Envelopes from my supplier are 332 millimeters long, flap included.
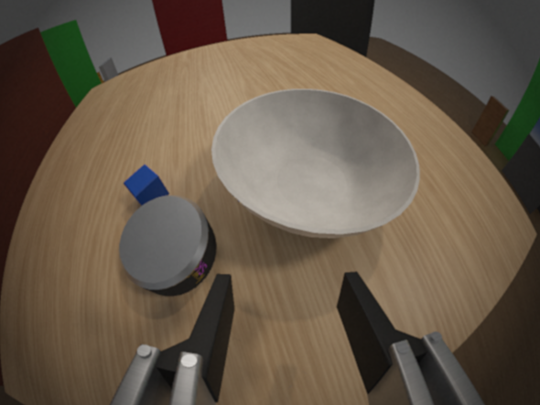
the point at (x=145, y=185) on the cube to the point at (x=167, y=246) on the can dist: 78 millimeters.
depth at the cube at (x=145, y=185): 185 millimeters.
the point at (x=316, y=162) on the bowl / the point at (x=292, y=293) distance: 141 millimeters.
